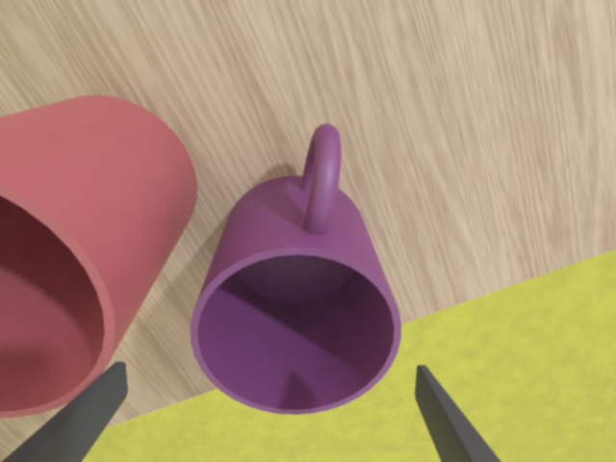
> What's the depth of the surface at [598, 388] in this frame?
approximately 141.1 centimetres
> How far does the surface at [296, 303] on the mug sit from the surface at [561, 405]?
approximately 161.7 centimetres
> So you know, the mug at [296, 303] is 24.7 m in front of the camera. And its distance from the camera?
That 24.7 m doesn't fit this picture. I'd estimate 24.7 centimetres.
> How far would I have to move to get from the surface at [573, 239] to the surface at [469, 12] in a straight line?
approximately 14.5 centimetres
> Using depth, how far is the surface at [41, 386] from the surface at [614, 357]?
approximately 169.5 centimetres
